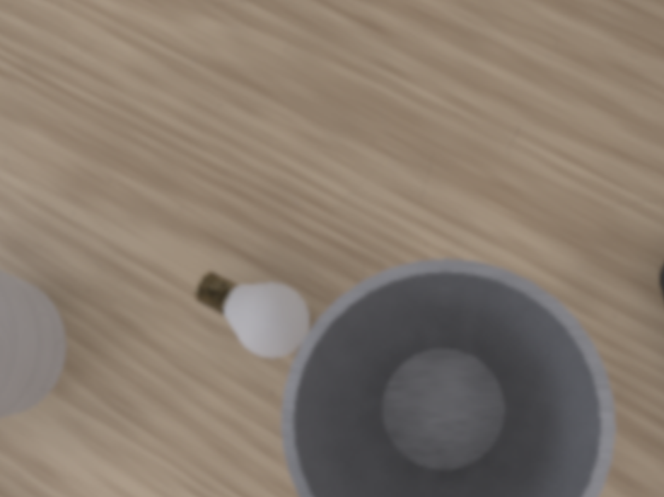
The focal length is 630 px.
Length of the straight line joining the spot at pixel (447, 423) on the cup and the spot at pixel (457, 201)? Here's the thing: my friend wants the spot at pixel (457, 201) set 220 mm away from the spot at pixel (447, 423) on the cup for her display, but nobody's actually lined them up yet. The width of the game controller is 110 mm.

88 mm

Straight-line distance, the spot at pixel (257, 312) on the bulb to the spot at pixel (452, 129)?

108 mm

